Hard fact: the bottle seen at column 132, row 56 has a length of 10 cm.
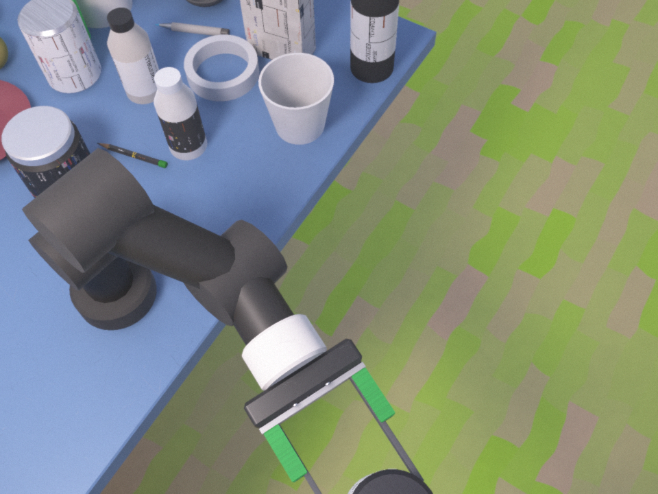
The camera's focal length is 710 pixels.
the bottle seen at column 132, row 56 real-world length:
10 cm
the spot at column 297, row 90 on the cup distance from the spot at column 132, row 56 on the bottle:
16 cm
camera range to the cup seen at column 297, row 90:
70 cm
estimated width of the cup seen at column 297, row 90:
7 cm
